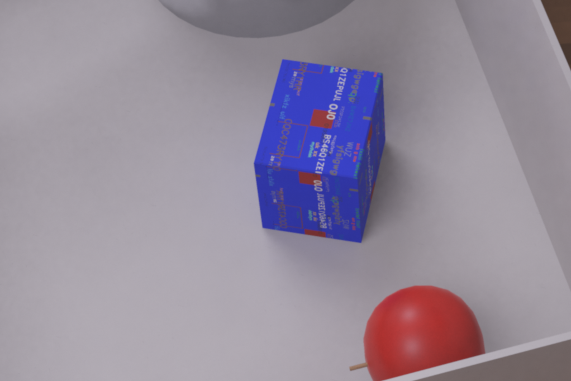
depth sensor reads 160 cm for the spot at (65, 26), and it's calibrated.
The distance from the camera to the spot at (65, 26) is 160 cm.
